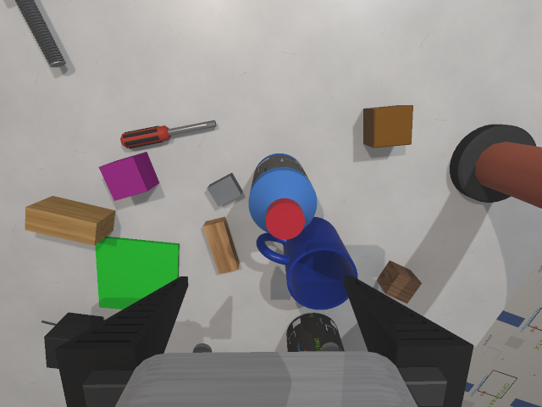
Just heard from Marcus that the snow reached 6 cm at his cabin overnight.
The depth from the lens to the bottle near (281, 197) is 24.6 cm.
